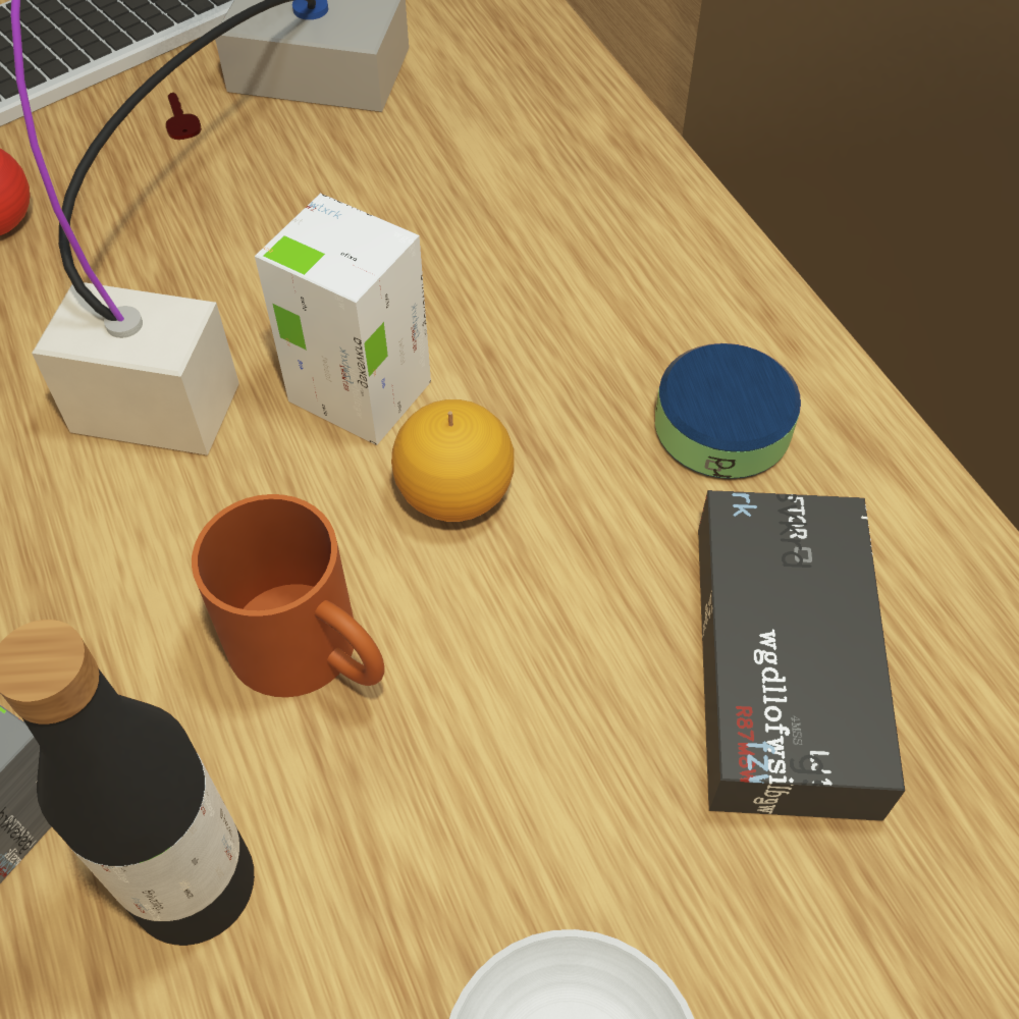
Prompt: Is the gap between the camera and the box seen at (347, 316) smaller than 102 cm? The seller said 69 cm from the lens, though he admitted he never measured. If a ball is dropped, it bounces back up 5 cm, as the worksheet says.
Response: yep

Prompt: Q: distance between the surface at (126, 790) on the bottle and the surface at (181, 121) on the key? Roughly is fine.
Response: about 63 cm

